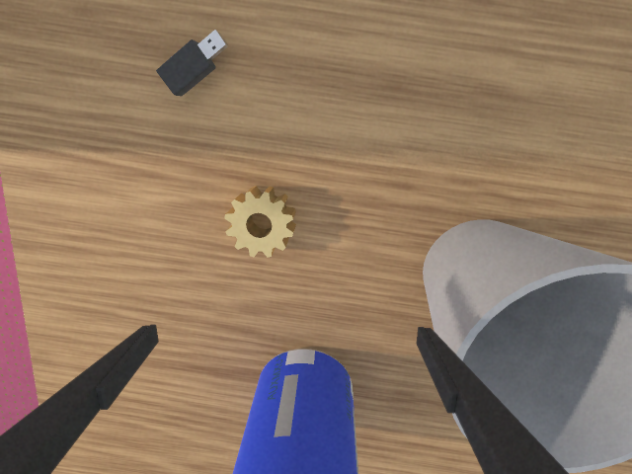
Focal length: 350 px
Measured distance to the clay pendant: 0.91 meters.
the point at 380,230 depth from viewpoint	0.21 meters
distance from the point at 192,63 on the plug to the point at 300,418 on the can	0.19 meters
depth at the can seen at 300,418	0.18 meters
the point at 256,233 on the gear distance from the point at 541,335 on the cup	0.17 meters
